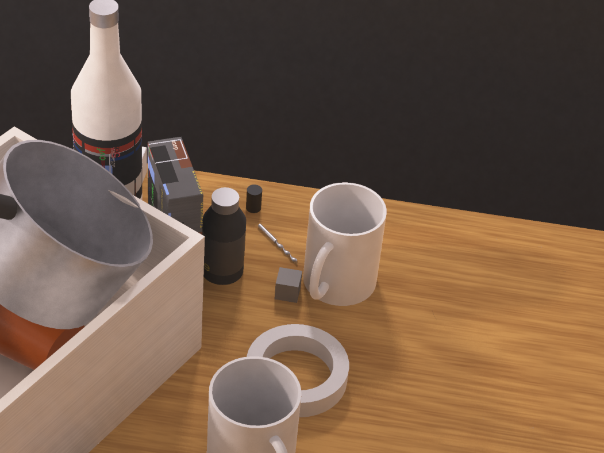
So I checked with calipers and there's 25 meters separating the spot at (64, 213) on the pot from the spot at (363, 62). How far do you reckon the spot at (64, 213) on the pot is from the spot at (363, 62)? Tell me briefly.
25 meters can't be right. It looks like about 0.57 meters.
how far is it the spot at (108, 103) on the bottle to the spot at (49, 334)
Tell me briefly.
It comes to 0.26 meters.
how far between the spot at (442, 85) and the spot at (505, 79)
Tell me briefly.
About 0.08 meters apart.
